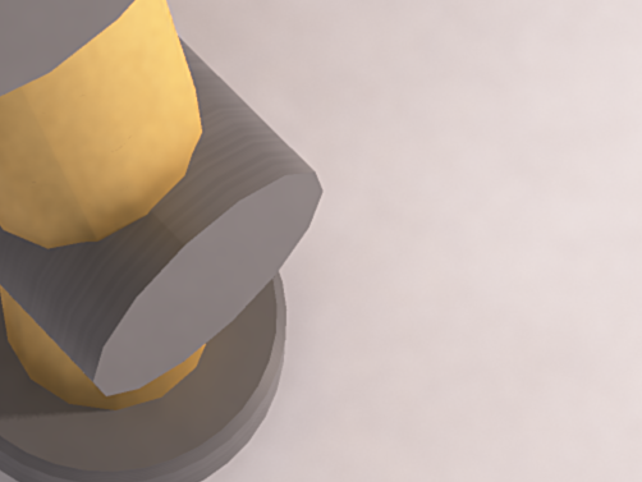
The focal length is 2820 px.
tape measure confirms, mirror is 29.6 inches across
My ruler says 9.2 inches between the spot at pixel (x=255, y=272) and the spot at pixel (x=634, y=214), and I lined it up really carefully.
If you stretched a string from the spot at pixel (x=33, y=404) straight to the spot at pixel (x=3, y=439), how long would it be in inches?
0.7 inches
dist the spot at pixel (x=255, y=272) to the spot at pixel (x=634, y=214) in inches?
9.2 inches
